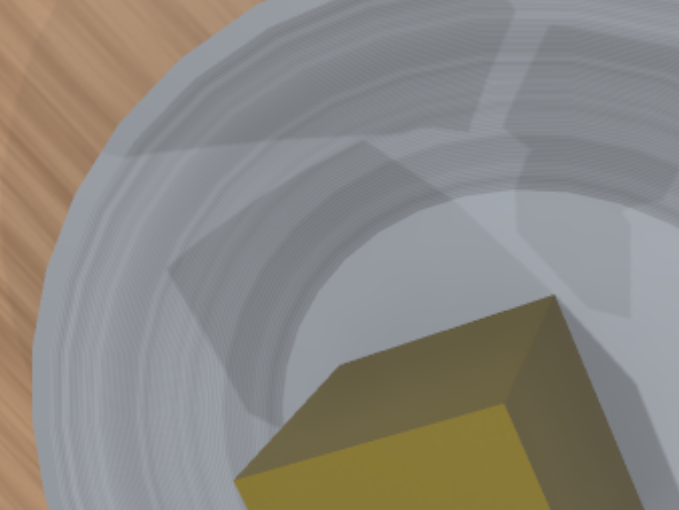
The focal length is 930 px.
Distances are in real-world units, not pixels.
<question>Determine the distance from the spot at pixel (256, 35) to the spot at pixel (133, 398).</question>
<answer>Around 6.2 cm.</answer>
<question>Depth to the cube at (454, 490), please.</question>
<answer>About 10.2 cm from the camera.</answer>
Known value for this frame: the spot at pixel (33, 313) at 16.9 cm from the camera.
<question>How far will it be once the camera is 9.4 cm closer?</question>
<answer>It works out to 7.5 cm.</answer>
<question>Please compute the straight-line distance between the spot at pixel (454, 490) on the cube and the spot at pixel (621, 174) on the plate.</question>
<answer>I get 4.7 cm.</answer>
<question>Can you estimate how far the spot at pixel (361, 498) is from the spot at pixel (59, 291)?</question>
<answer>Straight line: 5.5 cm.</answer>
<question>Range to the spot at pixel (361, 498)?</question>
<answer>That's 10.7 cm.</answer>
